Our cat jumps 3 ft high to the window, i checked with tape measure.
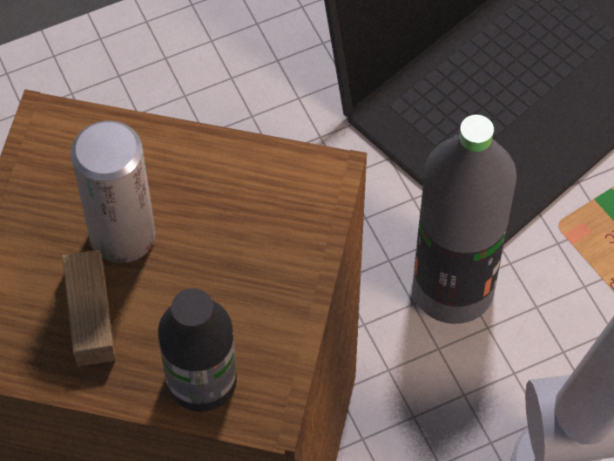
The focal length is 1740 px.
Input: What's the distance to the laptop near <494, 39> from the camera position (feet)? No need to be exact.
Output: 7
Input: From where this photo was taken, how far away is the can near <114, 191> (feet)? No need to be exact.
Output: 4
